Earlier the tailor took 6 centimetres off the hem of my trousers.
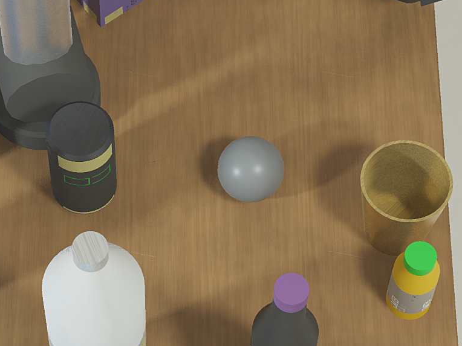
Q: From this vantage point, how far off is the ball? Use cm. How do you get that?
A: True size ≈ 6.5 cm
Edges: (217, 169), (283, 169)
Size in the image = 283 - 217 = 66 px
Focal length ≈ 1890 px
Depth = focal length · true size / size in the image = 1890 · 6.5 / 66 = 186.1 cm
